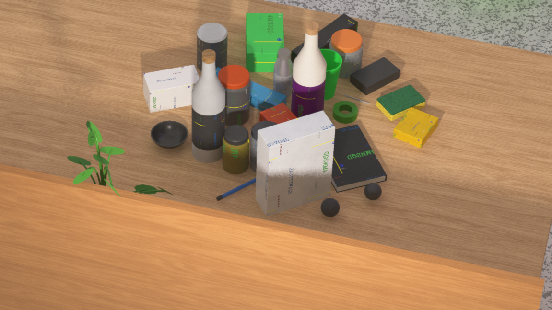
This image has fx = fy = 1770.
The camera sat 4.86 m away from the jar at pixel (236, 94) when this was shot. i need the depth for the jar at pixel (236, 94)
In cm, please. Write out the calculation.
Distance ≈ 486.0 cm, as given
No estimate is needed, so the answer is 486.0 cm.
